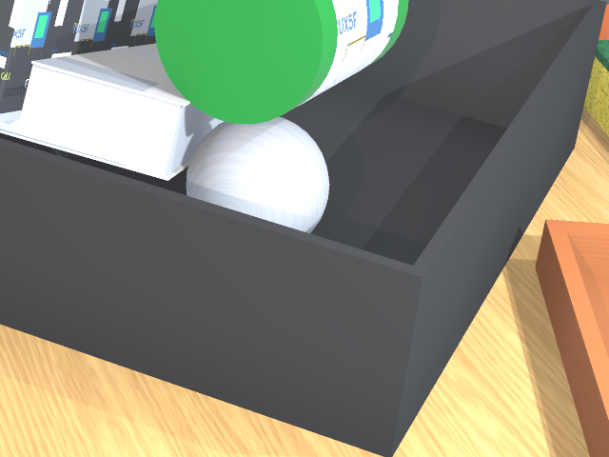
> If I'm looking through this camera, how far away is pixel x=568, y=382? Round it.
60 cm.
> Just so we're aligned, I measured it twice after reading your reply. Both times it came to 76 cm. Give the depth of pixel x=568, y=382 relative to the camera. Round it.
76 cm.
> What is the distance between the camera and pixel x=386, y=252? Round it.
83 cm.
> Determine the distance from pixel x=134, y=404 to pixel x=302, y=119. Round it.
29 cm.
